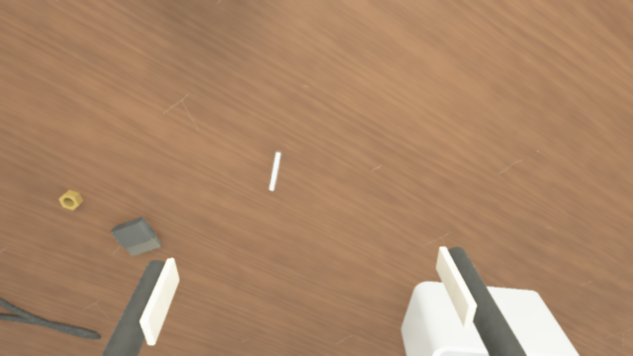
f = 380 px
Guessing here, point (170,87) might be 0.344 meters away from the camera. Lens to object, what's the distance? 0.253 meters
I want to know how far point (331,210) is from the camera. 0.301 meters
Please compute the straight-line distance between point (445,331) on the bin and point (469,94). 0.18 meters
